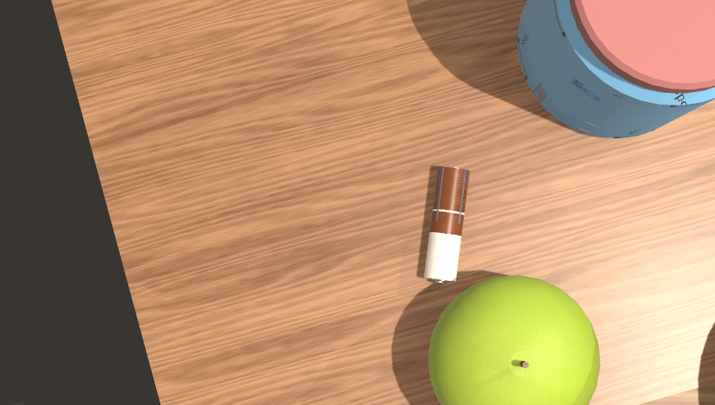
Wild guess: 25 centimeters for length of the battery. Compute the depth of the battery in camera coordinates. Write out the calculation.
Actual span: about 5.1 cm
Endpoints: (439, 283), (454, 167)
Span in pixels = sqrt((454 - 439)^2 + (283 - 167)^2) = 117 px
Focal length: about 1590 px
Distance from the camera = focal length * actual span / span in pixels = 1590 * 5.1 / 117 = 69.3 cm
